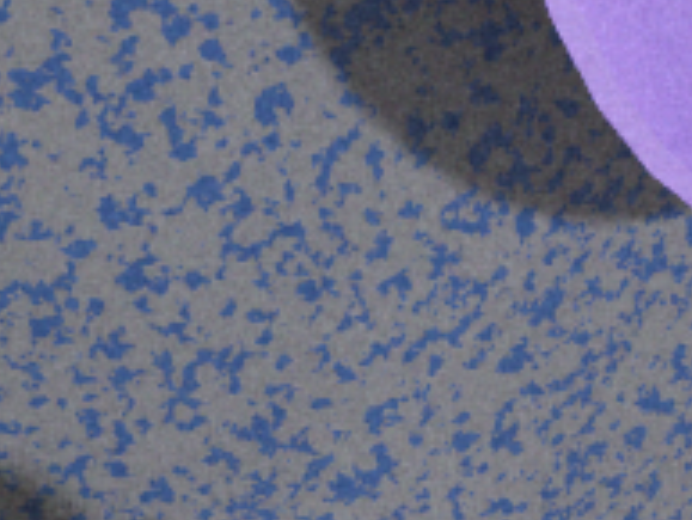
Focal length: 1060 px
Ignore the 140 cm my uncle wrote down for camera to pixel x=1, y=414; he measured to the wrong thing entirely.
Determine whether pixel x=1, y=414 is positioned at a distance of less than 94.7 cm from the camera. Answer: Yes.
